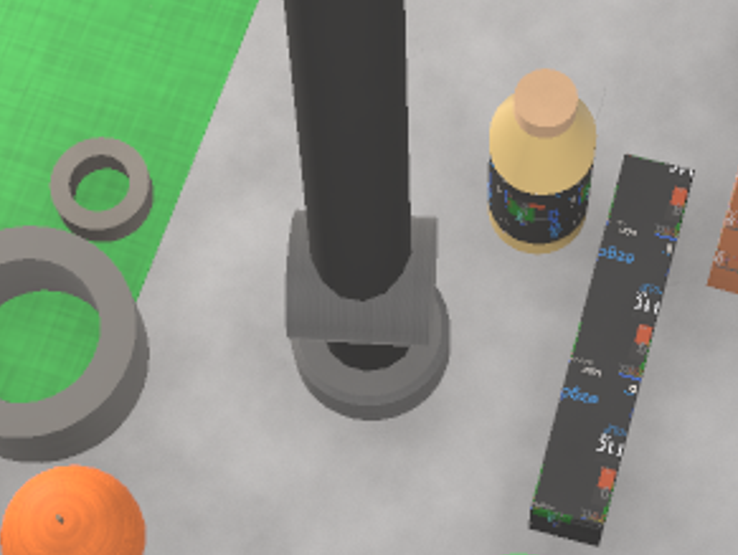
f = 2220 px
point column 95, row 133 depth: 119.7 centimeters
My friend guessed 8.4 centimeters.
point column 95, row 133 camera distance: 119.7 centimeters
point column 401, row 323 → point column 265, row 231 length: 17.1 centimeters
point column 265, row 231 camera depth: 117.4 centimeters
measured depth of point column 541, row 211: 110.6 centimeters
